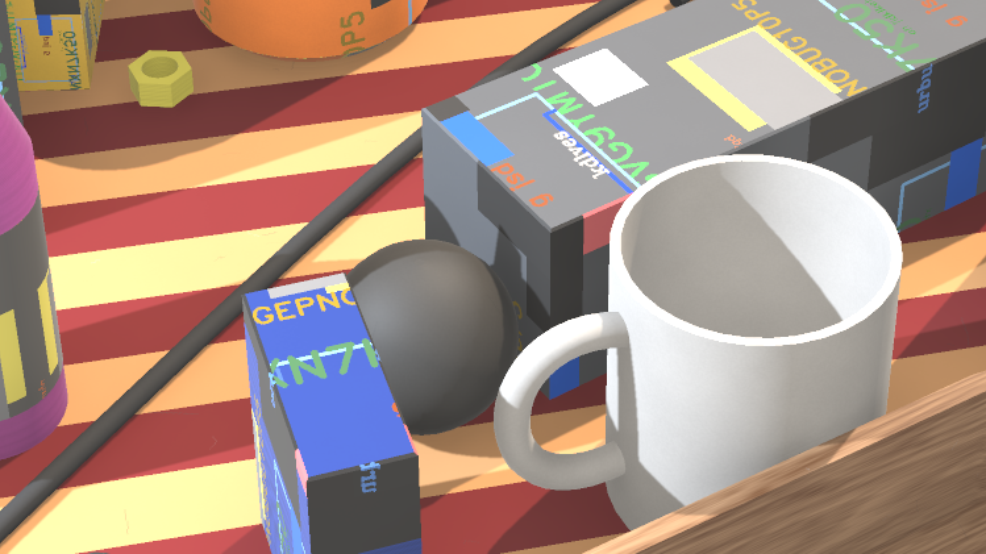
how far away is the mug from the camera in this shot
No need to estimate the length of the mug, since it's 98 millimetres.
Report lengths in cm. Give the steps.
True size = 9.8 cm (given)
Endpoints: (493, 421), (898, 236)
Size in pixels = √((898 − 493)² + (421 − 236)²) = 445 px
Focal length ≈ 2520 px
Distance = focal length × true size ÷ size in pixels = 2520 × 9.8 ÷ 445 = 55.5 cm
